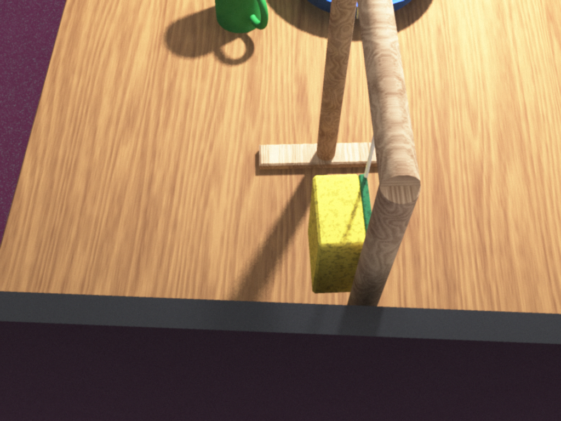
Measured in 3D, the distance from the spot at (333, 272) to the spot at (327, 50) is 24.4cm.
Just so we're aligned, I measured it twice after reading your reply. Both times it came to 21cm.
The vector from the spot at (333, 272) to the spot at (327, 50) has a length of 21cm.
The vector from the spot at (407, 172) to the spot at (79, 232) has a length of 43.4cm.
